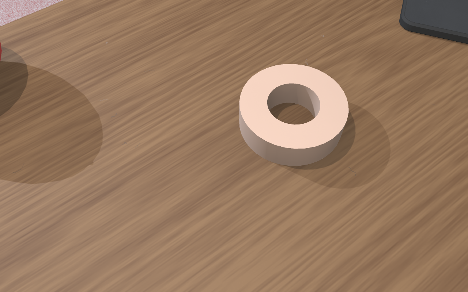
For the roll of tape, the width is 64 millimetres.
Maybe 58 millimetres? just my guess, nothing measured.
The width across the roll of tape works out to 64 millimetres.
